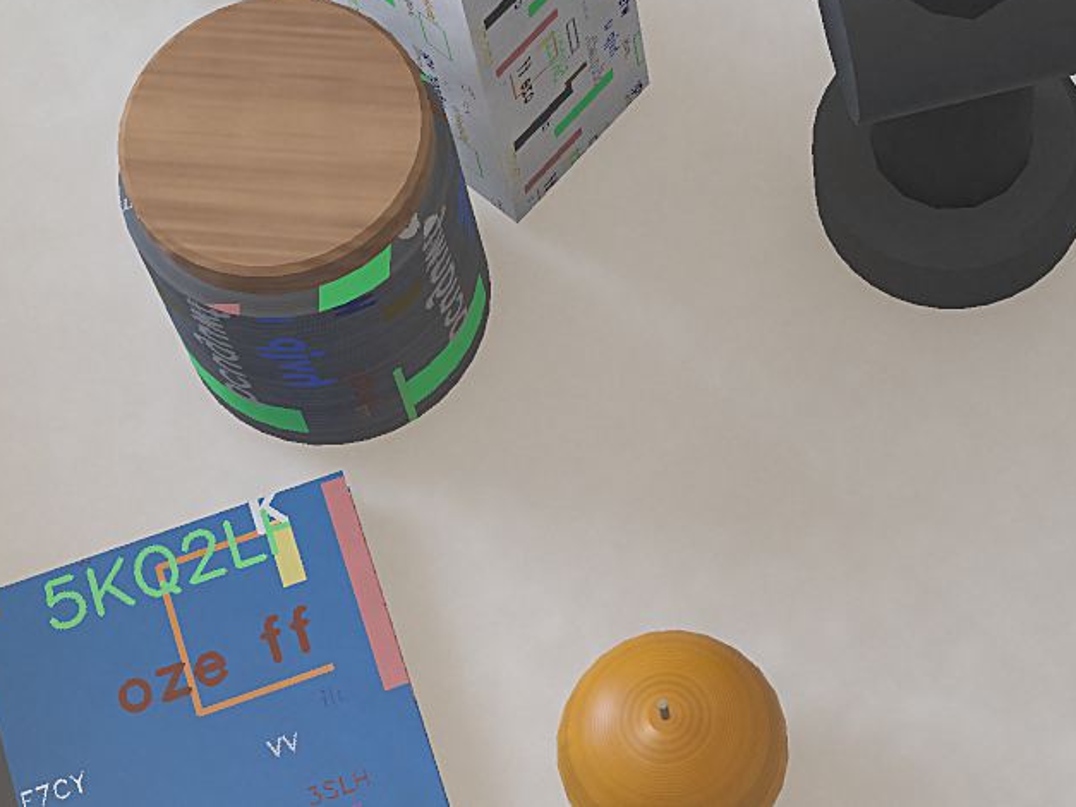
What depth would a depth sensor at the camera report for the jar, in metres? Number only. 0.892
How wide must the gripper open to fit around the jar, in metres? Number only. 0.084
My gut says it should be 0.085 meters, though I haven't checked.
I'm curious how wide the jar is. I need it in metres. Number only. 0.084
